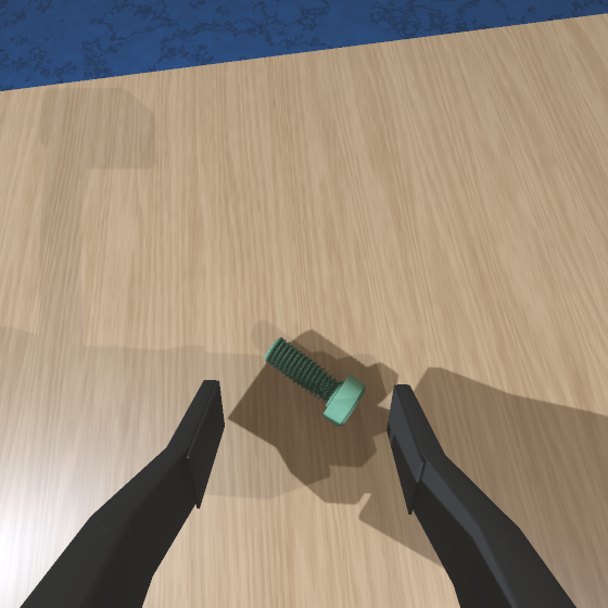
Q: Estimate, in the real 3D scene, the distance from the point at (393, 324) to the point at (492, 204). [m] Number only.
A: 0.076
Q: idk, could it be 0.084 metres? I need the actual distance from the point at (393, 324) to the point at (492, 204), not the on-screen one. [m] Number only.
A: 0.076
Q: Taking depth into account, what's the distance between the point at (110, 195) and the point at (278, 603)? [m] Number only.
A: 0.191
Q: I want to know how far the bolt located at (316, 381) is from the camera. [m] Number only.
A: 0.125
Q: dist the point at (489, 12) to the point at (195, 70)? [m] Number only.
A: 1.779
